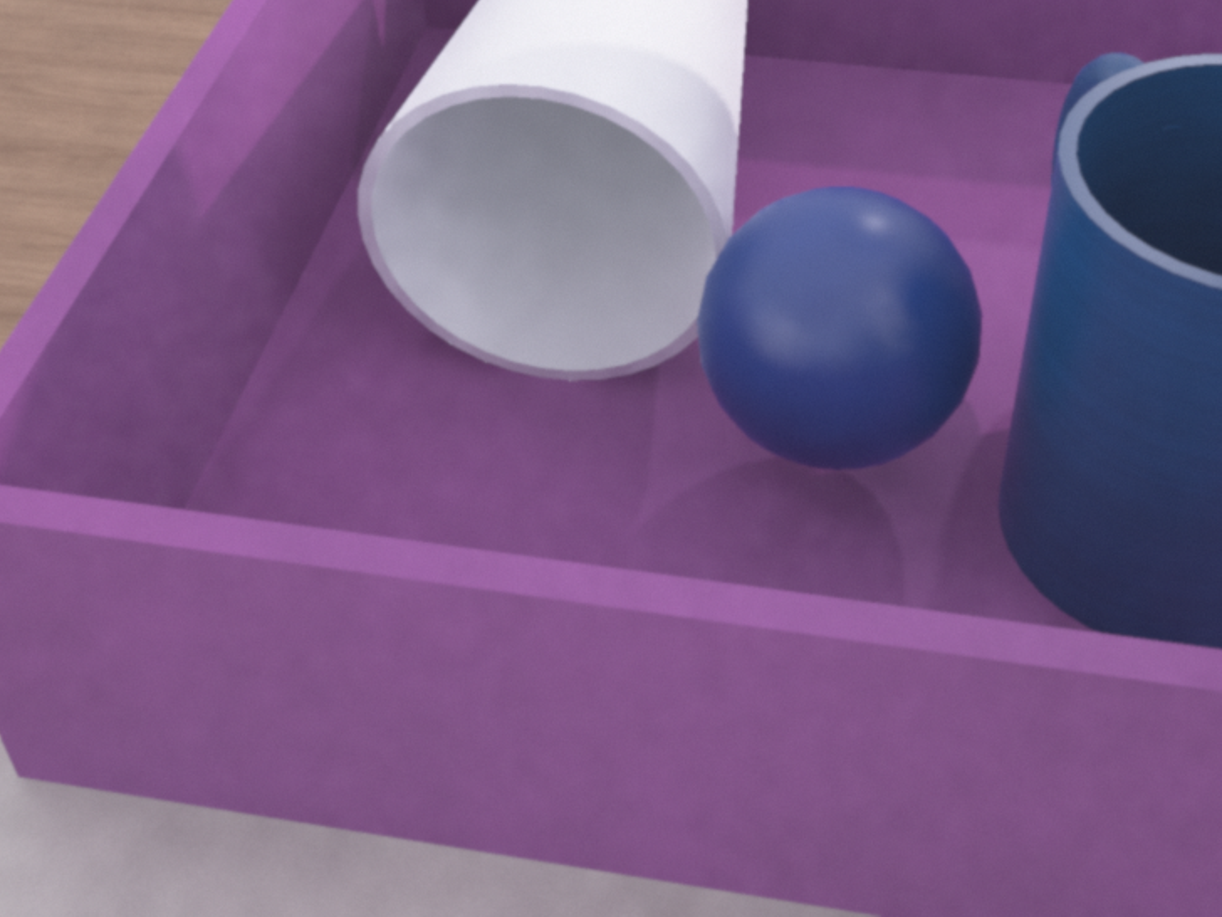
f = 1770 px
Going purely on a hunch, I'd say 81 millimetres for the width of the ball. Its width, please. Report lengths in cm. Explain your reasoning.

Depth ~ 34.0 cm
Edge pixels: (697, 328), (981, 328)
Span in pixels = 981 - 697 = 284 px
Actual span = depth * span in pixels / focal length = 34.0 * 284 / 1770 = 5.5 cm
